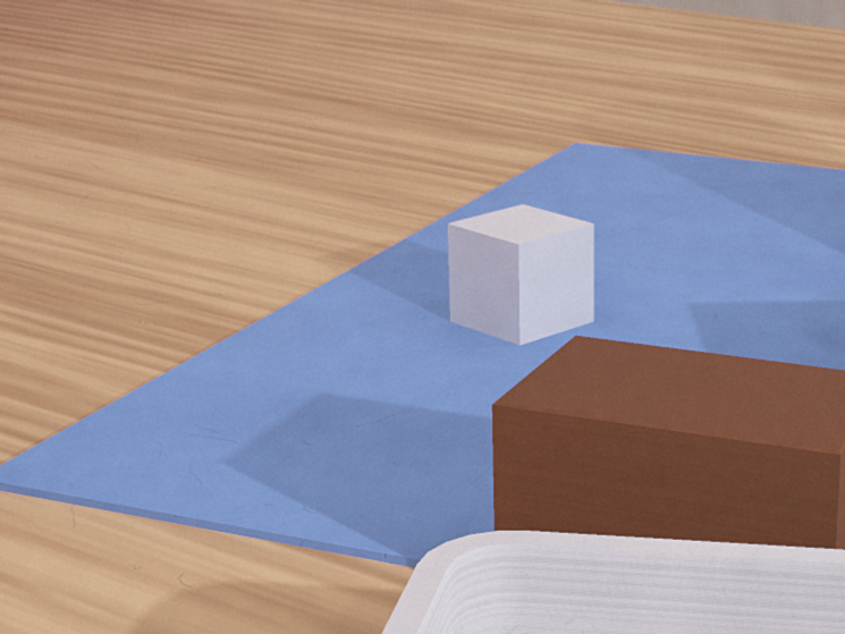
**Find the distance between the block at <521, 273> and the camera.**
634 mm

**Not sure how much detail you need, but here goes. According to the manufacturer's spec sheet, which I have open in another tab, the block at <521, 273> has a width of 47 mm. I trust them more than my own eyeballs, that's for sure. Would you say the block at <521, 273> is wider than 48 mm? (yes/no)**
No

